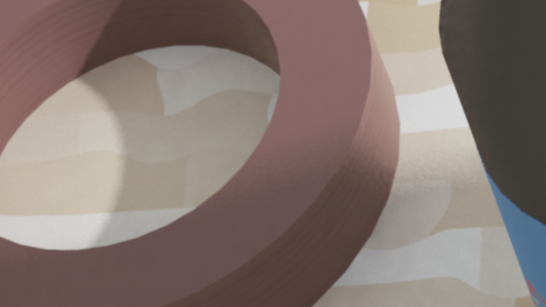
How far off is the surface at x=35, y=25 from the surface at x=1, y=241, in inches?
2.5 inches
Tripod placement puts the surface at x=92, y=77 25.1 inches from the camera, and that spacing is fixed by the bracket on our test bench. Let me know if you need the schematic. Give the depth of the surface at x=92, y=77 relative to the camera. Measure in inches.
25.1 inches
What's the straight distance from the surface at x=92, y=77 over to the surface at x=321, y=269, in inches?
3.6 inches
